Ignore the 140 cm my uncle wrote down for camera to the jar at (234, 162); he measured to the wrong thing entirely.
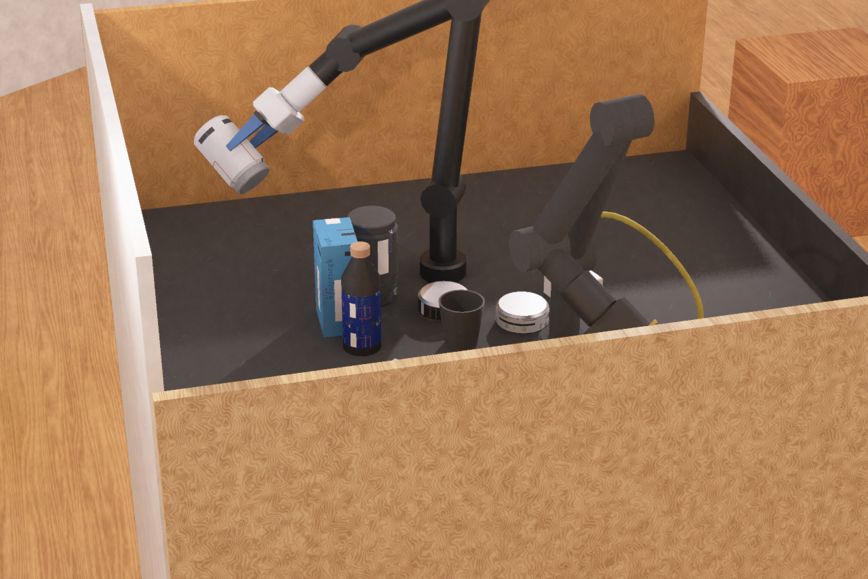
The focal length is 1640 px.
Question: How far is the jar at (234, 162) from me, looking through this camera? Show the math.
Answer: Physical span ~ 13.3 cm
Edge pixels: (205, 124), (257, 184)
Apparent span = sqrt((257 - 205)**2 + (184 - 124)**2) = 79 px
Depth = focal length * physical span / apparent span = 1640 * 13.3 / 79 = 276.1 cm
